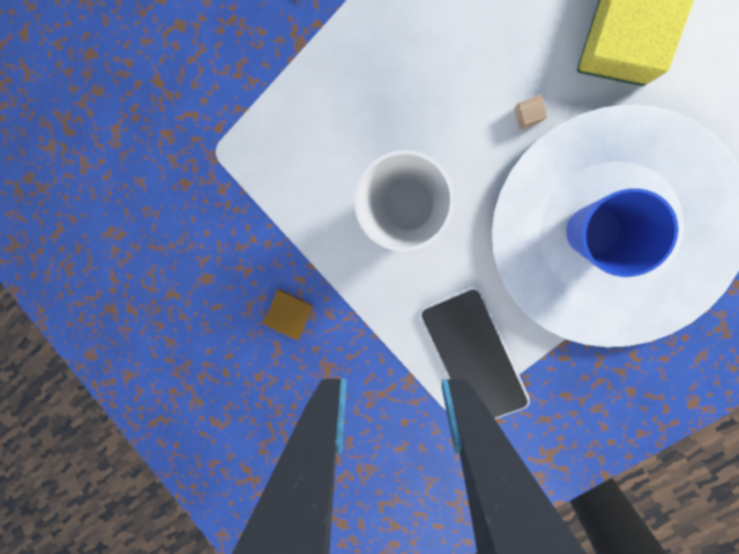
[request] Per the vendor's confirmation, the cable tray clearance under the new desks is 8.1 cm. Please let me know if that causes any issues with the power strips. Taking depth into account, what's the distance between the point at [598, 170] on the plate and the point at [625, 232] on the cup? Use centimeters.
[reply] 6.9 cm
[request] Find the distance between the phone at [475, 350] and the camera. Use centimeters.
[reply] 45.1 cm
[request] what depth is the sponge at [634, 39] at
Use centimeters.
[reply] 35.8 cm
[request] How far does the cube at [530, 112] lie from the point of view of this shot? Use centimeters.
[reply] 39.4 cm
